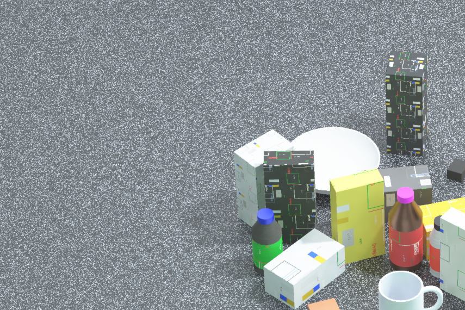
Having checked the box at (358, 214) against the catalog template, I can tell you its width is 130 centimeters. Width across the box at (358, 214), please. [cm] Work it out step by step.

130 centimeters can't be right, so I'll go by the picture.
Depth ≈ 446.4 cm
Edges: (331, 217), (384, 214)
Apparent size = √((384 − 331)² + (217 − 214)²) = 53 px
Focal length ≈ 2470 px
Actual size = depth × apparent size / focal length = 446.4 × 53 / 2470 = 9.6 cm
